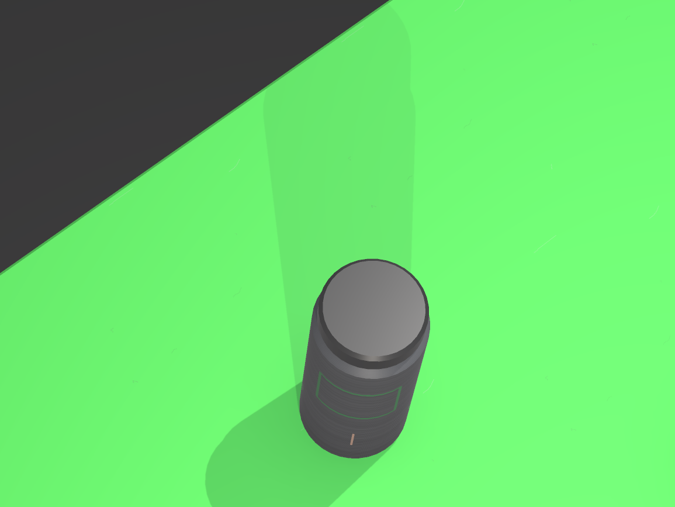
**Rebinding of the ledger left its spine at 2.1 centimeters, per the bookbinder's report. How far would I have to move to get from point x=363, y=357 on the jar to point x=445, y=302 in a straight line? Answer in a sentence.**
As the crow flies, point x=363, y=357 on the jar to point x=445, y=302 is 18.6 centimeters.

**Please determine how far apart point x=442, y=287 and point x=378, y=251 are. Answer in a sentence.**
From point x=442, y=287 to point x=378, y=251 it is 4.2 centimeters.

